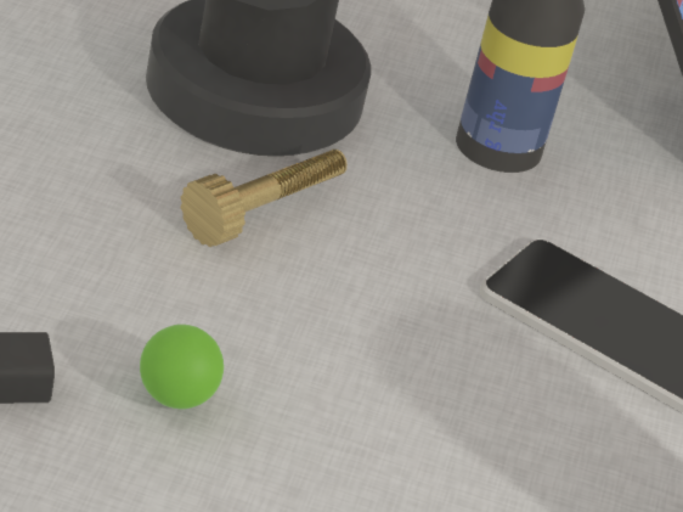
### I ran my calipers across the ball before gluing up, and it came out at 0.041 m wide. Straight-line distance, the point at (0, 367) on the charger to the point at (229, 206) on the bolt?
0.182 m

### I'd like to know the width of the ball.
The stated value is 0.041 m.

